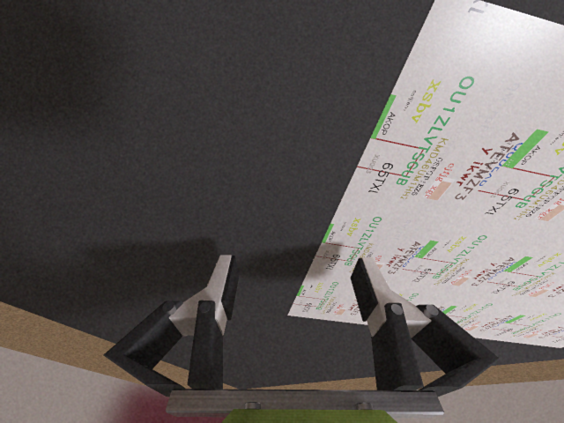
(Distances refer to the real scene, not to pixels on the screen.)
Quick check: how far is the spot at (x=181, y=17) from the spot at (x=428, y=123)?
~9.5 centimetres

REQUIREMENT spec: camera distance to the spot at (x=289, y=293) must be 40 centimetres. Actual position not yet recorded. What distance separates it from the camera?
~16.5 centimetres

